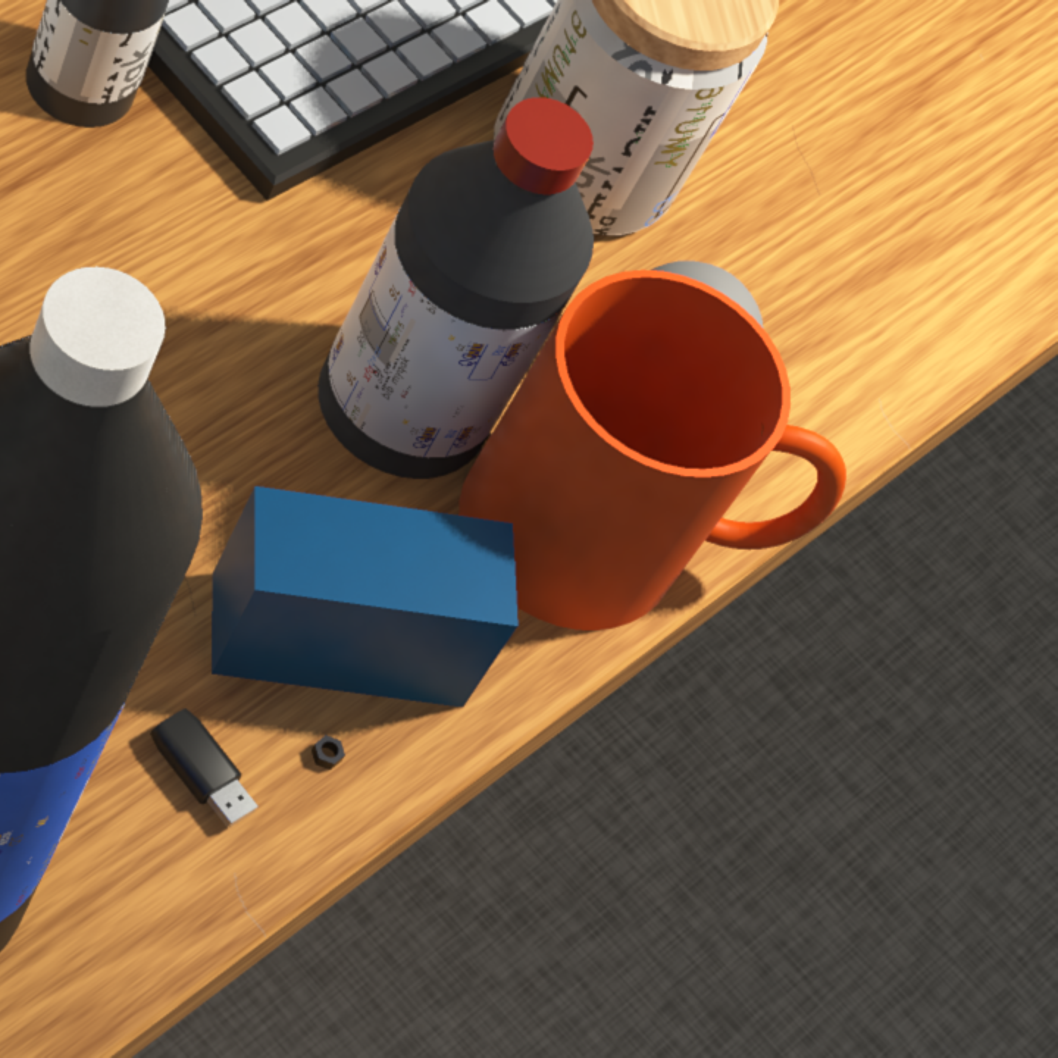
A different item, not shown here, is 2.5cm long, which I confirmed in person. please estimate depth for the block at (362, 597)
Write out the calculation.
True size ≈ 10.7 cm
Edge pixels: (212, 577), (516, 617)
Size in pixels = √((516 - 212)² + (617 - 577)²) = 307 px
Focal length ≈ 3080 px
Distance from the camera = focal length × true size / size in pixels = 3080 × 10.7 / 307 = 107.3 cm
